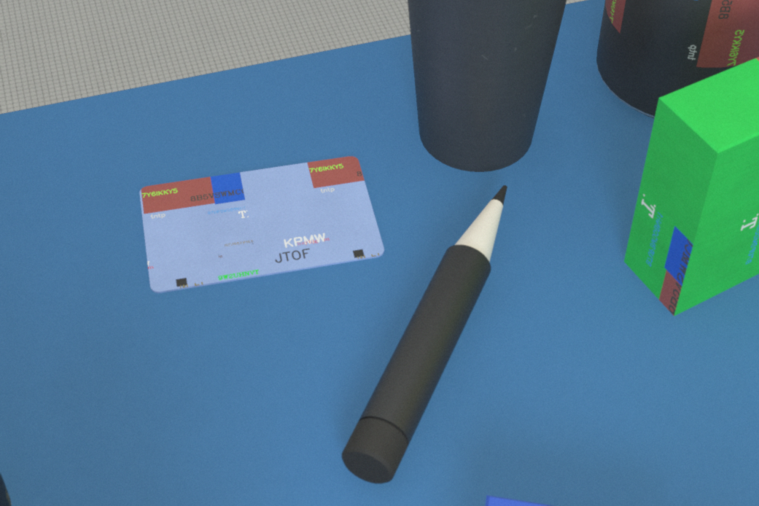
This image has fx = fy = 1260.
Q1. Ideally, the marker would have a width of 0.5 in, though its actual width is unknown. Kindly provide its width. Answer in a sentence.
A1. For the marker, the width is 0.7 in.

